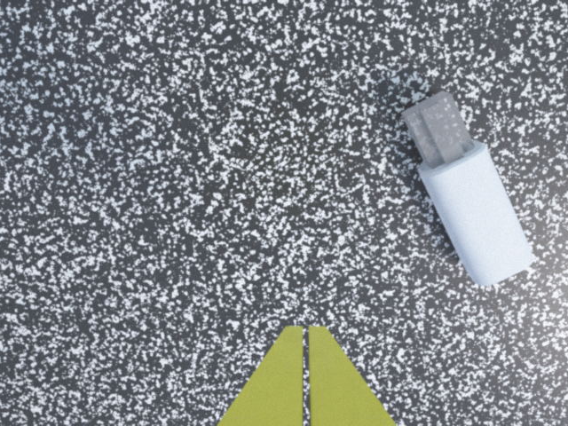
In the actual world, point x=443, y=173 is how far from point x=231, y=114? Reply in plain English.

About 5.5 cm.

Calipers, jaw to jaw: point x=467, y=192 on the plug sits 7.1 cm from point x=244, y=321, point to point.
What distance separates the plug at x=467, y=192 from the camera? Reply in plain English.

14.1 cm from the camera.

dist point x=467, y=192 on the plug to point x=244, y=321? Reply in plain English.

7.1 cm, as you mentioned.

